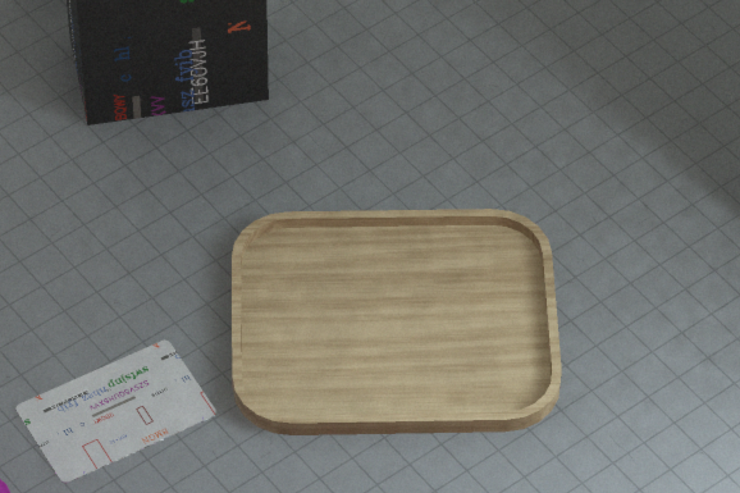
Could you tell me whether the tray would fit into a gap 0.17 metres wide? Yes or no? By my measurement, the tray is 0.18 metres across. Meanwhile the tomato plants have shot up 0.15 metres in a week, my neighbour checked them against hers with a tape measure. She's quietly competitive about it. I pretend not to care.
no
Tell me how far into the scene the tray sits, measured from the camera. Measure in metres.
~1.74 metres
